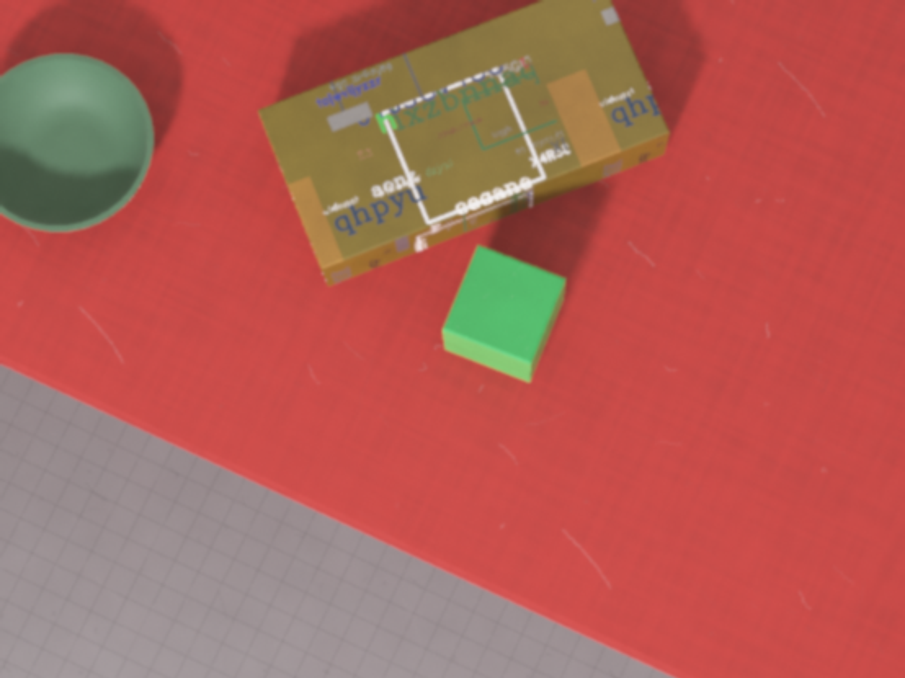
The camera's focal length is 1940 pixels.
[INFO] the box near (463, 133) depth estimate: 0.98 m.
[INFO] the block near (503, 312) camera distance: 0.95 m.
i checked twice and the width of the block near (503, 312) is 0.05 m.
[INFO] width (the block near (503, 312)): 0.05 m.
